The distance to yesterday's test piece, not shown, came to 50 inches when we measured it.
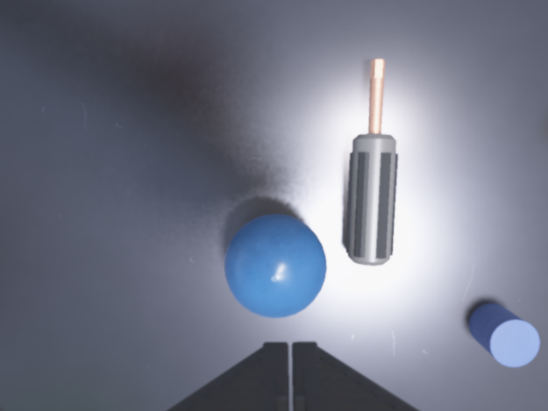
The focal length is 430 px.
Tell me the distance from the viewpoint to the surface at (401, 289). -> That's 9.9 inches.
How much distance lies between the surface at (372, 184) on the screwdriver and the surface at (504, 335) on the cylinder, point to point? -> 4.2 inches
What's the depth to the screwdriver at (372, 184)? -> 8.8 inches.
